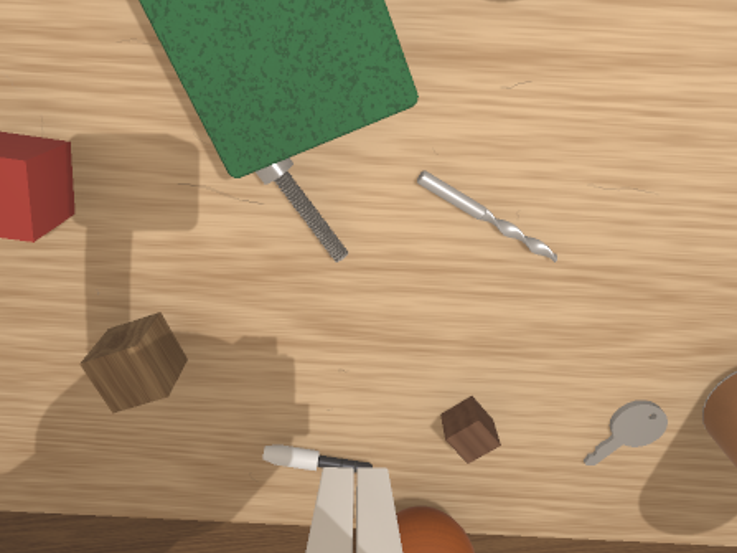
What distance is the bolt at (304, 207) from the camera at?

Around 0.231 m.

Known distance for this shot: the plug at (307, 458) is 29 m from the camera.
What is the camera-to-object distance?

About 0.296 m, going by the photo. Is 29 m a typo?

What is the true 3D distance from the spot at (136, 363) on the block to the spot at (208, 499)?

Around 0.119 m.

